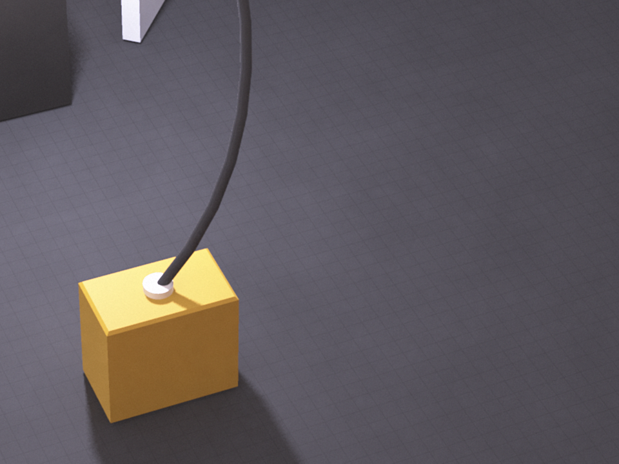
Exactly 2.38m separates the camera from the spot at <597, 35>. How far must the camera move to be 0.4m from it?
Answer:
1.98m
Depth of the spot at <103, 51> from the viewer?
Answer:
2.33m
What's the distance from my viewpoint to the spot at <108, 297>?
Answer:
1.88m
